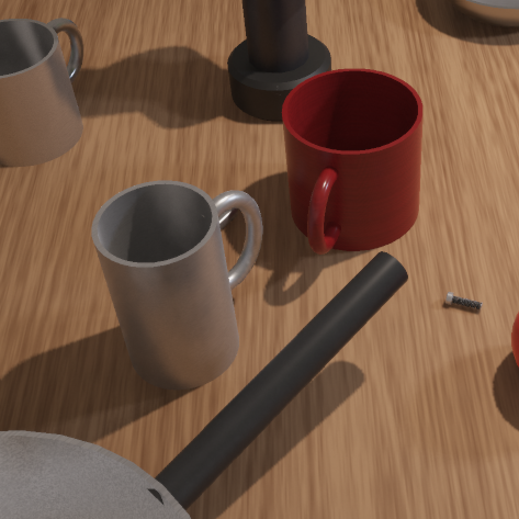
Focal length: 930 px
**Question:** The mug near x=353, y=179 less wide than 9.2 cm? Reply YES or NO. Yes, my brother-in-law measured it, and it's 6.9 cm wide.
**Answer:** YES

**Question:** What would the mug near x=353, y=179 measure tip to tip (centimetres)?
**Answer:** 9.8 cm

